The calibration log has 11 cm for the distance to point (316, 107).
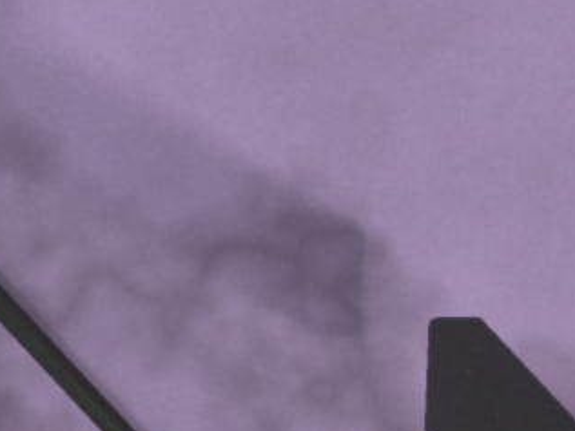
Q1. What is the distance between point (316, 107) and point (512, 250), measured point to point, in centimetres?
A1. 3.6 cm

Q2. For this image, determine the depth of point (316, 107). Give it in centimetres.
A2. 11 cm

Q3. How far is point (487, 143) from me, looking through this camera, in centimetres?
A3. 11.5 cm

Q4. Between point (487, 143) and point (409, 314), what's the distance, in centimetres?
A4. 2.8 cm

